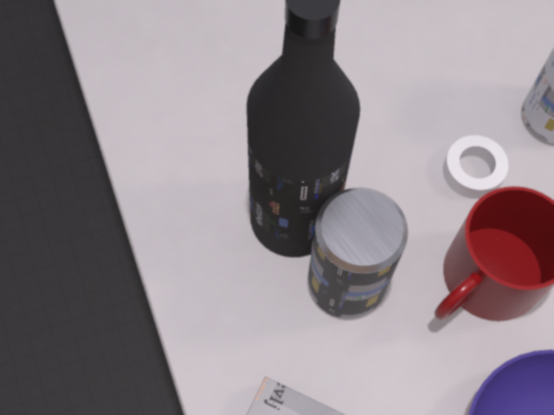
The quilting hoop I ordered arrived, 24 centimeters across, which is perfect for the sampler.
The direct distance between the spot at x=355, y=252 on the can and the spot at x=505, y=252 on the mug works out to 19 centimeters.
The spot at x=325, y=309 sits 67.9 centimeters from the camera.
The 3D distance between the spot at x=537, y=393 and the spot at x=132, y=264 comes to 97.7 centimeters.
